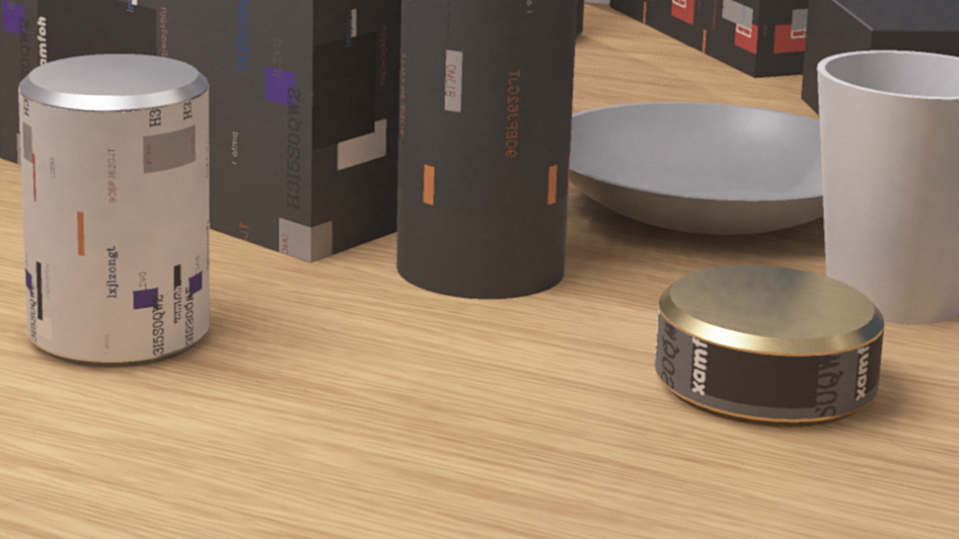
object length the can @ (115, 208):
125 mm
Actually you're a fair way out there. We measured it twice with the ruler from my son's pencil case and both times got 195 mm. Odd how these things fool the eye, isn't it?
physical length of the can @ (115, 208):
195 mm
